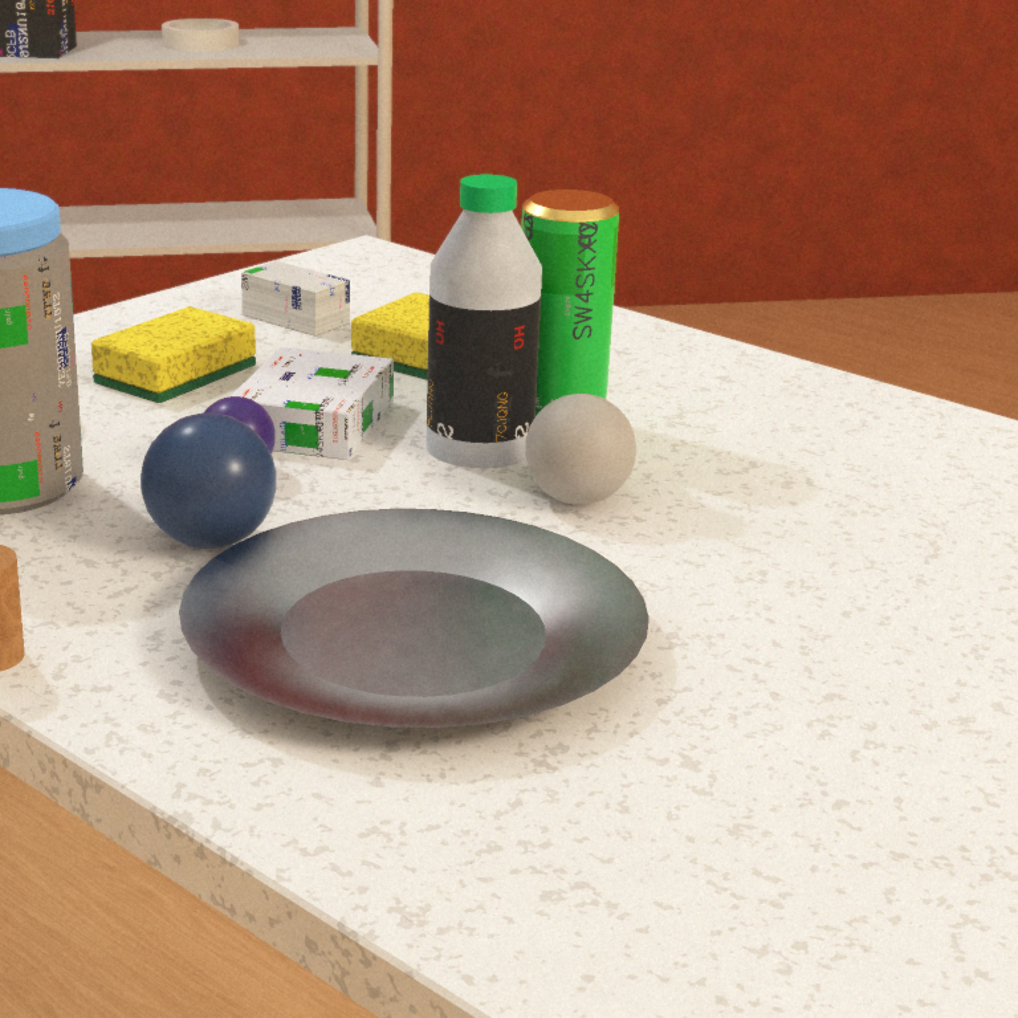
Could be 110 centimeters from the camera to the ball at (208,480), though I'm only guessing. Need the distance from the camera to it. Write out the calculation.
Actual size ~ 6.5 cm
Opposite edges: (160, 433), (256, 528)
Size in the image = sqrt((256 - 160)**2 + (528 - 433)**2) = 135 px
Focal length ~ 1820 px
Depth = focal length * actual size / size in the image = 1820 * 6.5 / 135 = 87.6 cm
